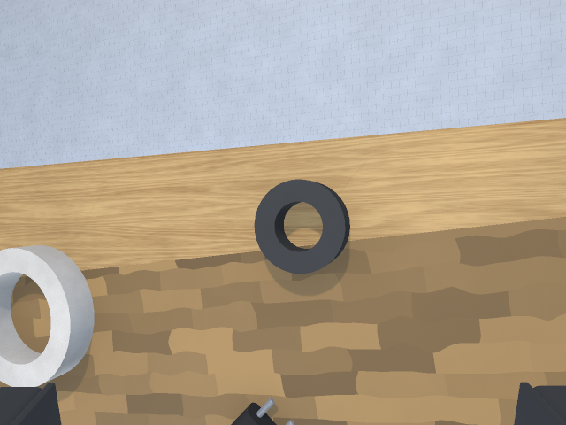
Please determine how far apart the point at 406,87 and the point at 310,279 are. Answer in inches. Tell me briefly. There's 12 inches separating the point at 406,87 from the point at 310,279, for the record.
The distance from the point at 406,87 to the point at 310,279 is 12 inches.
